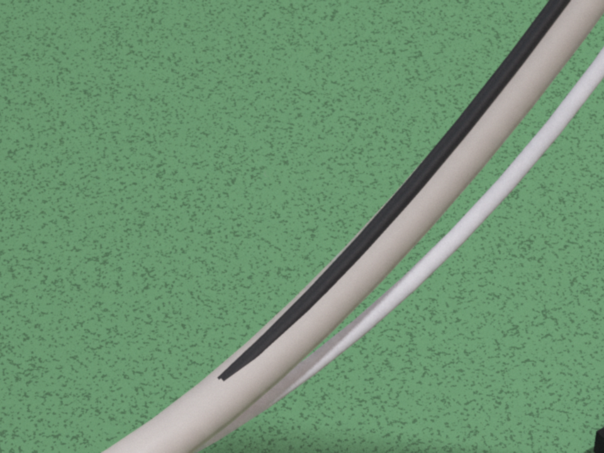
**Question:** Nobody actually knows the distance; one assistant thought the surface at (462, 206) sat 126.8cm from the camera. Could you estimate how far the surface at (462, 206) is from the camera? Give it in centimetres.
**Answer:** 95.3cm.

